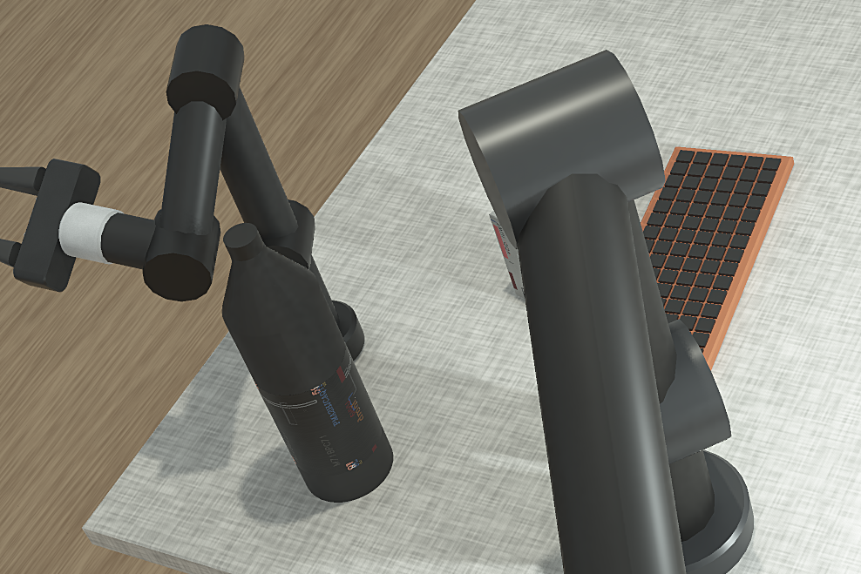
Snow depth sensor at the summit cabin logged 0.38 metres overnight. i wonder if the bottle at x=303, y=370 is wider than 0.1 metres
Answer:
nope
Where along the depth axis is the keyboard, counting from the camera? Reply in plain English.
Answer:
The range from the camera to the keyboard is 1.95 metres.
